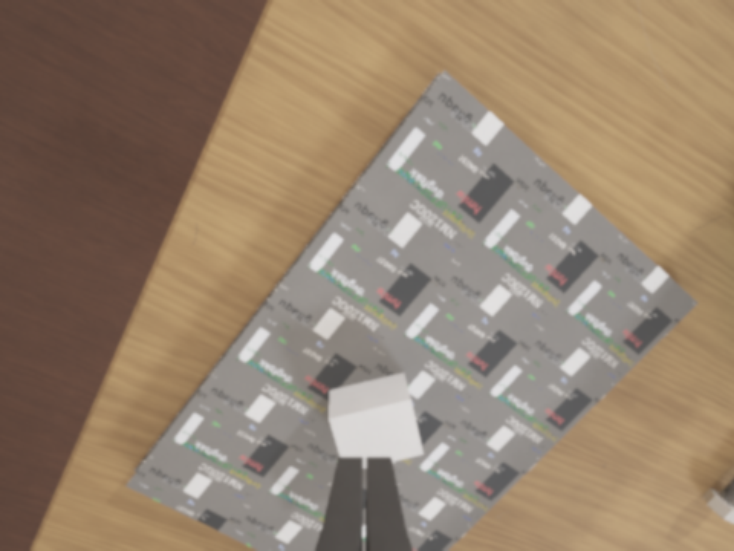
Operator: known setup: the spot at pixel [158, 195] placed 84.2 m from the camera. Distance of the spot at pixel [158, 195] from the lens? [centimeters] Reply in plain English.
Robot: I think there's been a mix-up: it looks like 84.2 cm, not 84.2 m.
